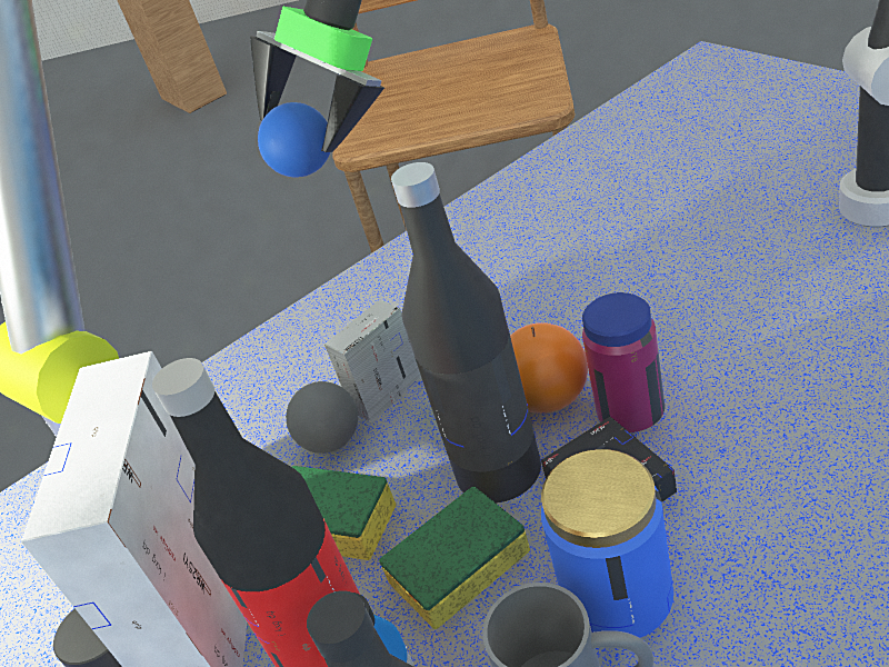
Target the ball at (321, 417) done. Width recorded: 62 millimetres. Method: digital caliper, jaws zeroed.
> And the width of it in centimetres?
6.2
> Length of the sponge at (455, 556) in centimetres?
9.8
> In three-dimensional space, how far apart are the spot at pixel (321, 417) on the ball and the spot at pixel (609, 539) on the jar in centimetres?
31.7
